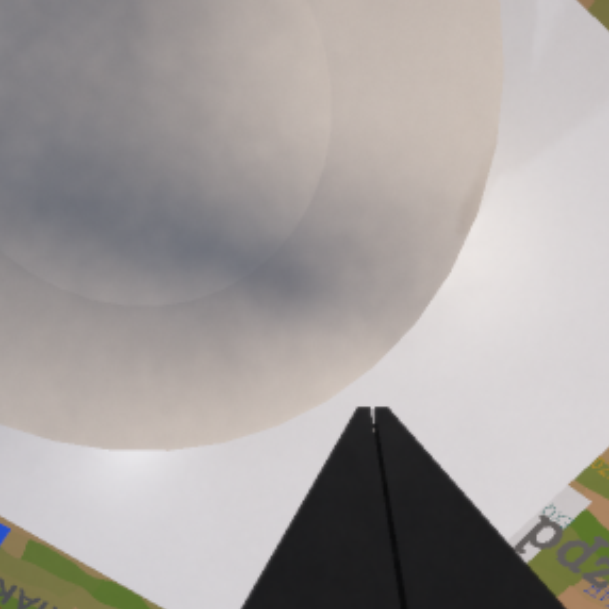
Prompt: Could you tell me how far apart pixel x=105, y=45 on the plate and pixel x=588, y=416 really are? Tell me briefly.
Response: Roughly 0.238 m in a straight line.

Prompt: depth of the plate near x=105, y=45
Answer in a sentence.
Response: It's about 0.177 m away.

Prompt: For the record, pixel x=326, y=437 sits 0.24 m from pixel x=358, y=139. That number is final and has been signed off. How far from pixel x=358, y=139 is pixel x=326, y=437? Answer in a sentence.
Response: It comes to 0.24 m.

